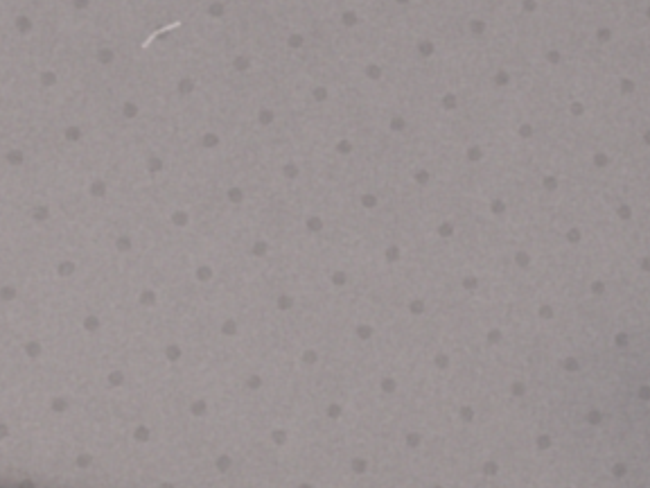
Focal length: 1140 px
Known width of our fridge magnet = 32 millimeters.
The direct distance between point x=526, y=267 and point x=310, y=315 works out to 40 millimeters.
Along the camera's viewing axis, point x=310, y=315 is 204 millimeters out.
